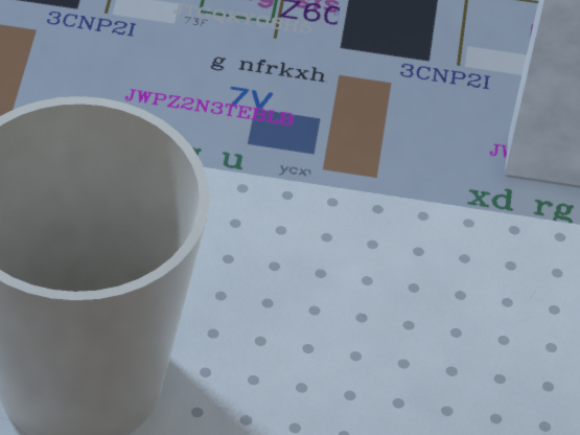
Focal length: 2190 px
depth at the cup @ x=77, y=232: 687 mm.
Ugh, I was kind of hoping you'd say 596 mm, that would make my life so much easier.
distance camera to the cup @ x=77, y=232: 687 mm.
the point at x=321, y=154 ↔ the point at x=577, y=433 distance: 1304 mm.
